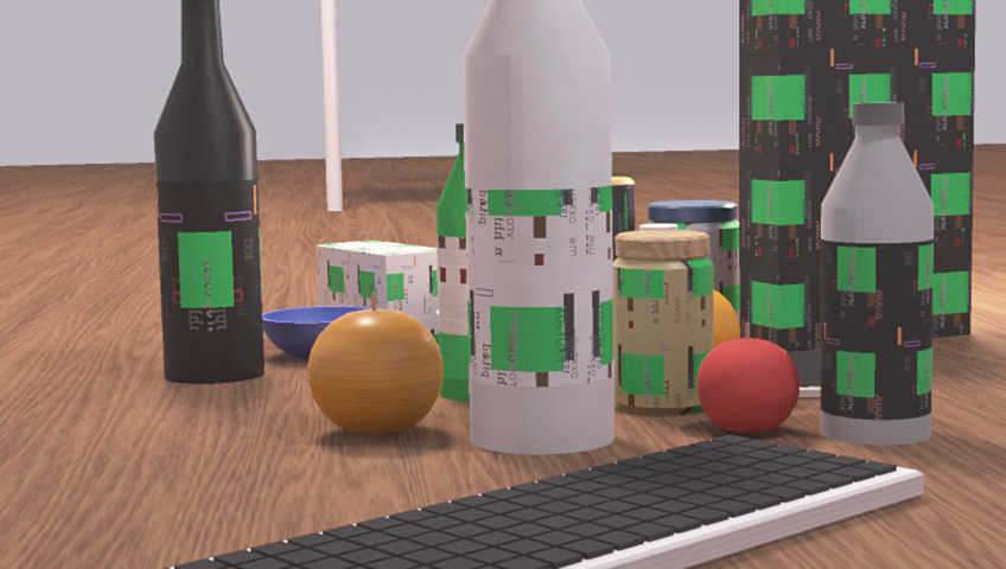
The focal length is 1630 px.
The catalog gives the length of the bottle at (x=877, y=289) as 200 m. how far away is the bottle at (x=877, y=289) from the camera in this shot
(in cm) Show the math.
200 m can't be right, so I'll go by the picture.
Real span ~ 20.0 cm
Endpoints: (876, 444), (878, 103)
Span in the image = sqrt((878 - 876)**2 + (444 - 103)**2) = 341 px
Depth = focal length * real span / span in the image = 1630 * 20.0 / 341 = 95.6 cm
